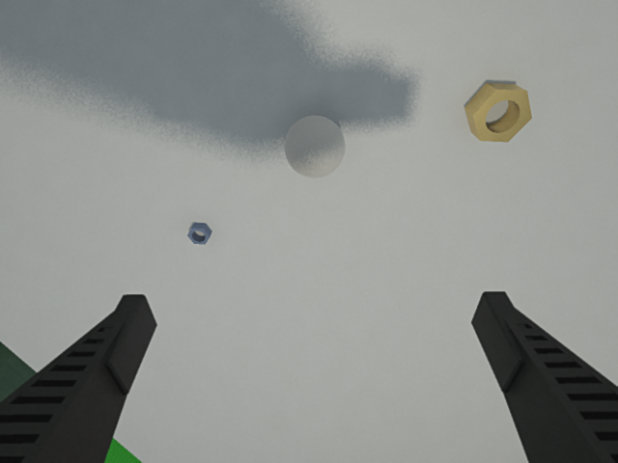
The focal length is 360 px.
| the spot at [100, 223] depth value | 30 cm. |
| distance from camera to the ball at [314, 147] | 21.7 cm. |
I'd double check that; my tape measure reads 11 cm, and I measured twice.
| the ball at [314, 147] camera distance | 11 cm. |
